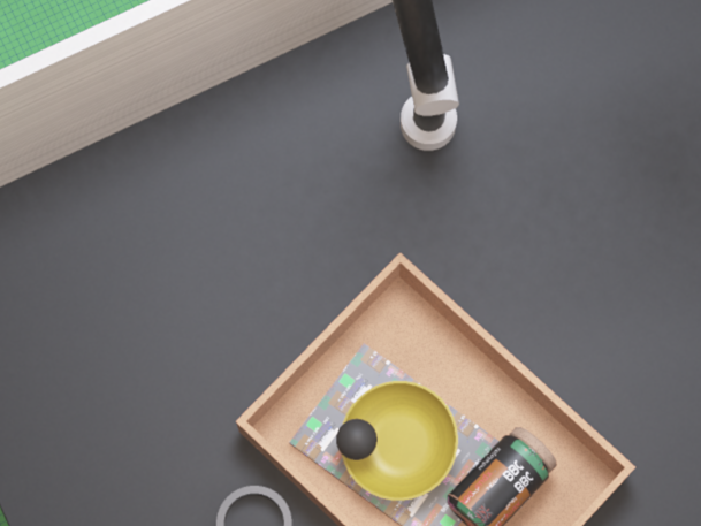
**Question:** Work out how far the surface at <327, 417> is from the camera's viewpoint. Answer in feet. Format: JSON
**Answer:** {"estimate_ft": 8.4}

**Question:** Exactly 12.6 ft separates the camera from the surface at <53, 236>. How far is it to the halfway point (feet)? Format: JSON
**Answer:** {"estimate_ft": 6.3}

